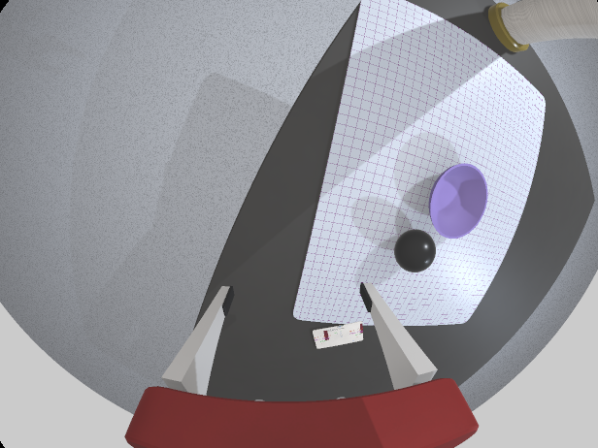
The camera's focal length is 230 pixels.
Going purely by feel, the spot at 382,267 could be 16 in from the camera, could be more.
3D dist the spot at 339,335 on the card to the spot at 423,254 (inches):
8
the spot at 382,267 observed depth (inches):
12
